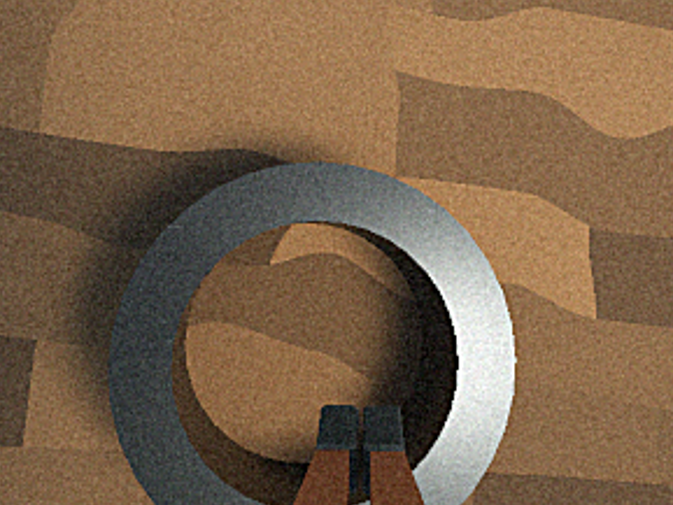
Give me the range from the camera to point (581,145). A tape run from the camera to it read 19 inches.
19 inches
